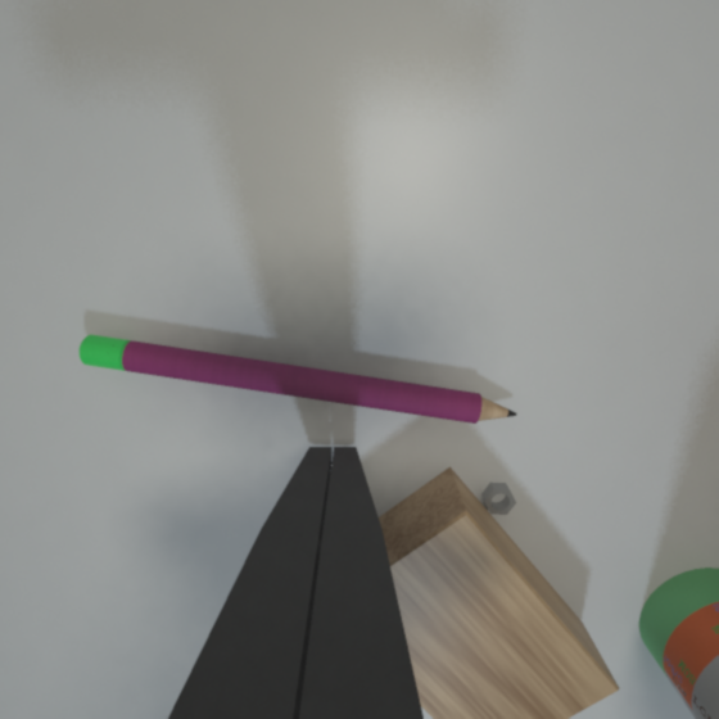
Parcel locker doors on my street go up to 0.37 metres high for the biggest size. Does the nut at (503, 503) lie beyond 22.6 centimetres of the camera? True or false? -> false
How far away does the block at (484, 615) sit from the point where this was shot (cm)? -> 14.2
